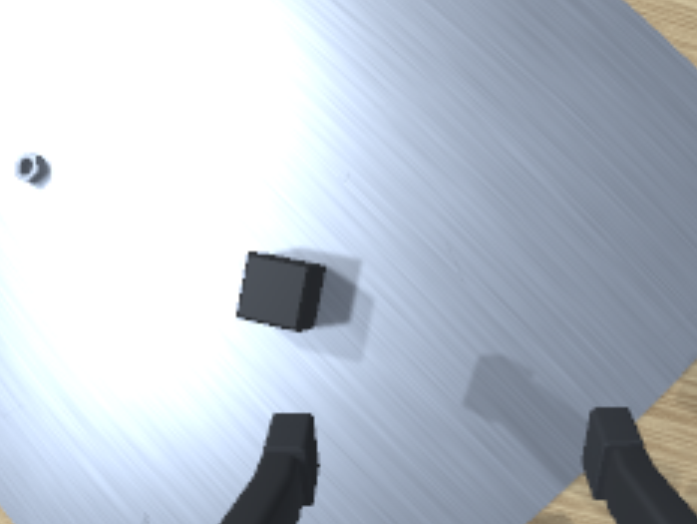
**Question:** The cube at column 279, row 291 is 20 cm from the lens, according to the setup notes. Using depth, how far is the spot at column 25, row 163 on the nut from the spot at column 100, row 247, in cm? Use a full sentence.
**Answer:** From the spot at column 25, row 163 on the nut to the spot at column 100, row 247 it is 5 cm.

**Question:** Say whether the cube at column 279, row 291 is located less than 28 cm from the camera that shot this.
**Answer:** Yes.

